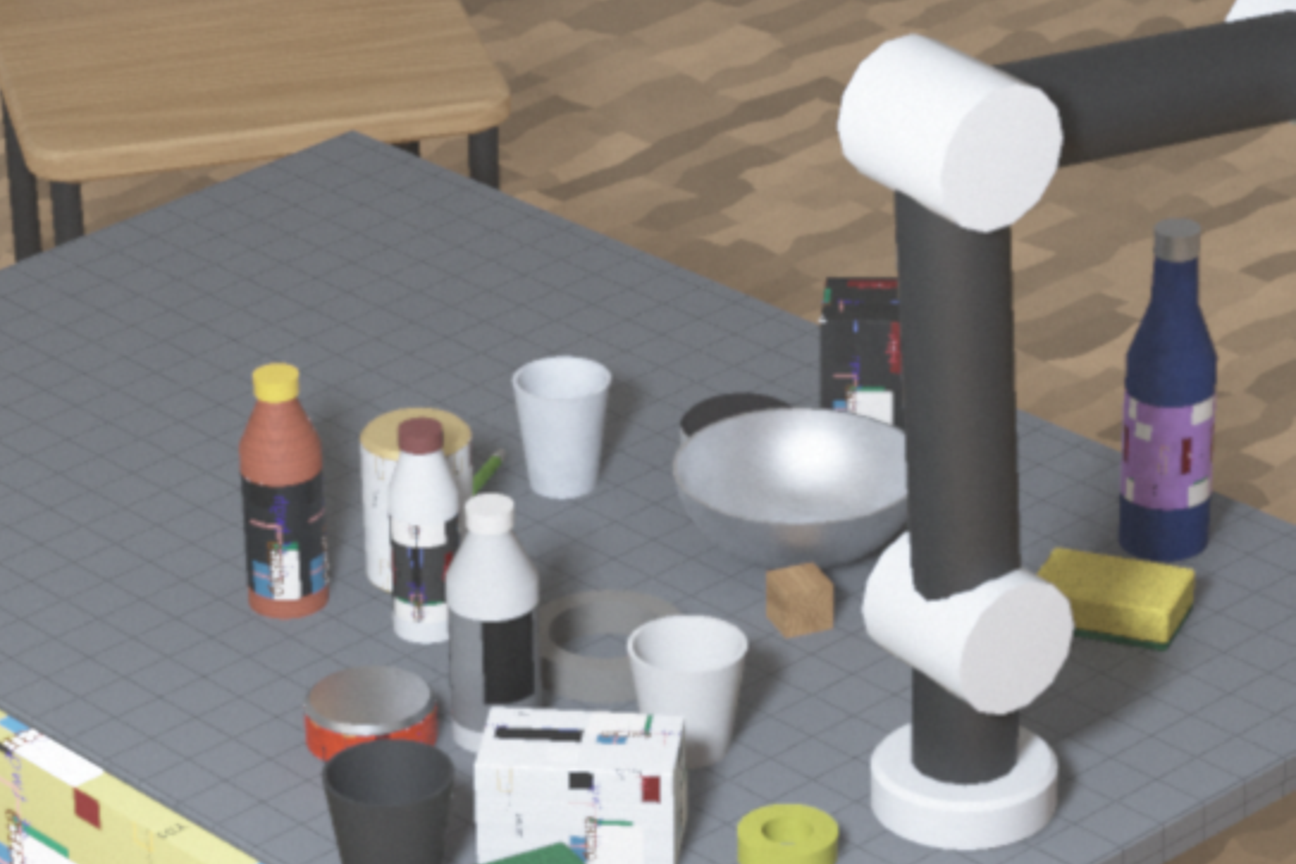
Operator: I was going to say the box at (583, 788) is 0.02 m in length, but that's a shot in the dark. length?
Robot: 0.13 m.
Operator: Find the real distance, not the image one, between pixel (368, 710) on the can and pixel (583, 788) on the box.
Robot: 0.2 m.
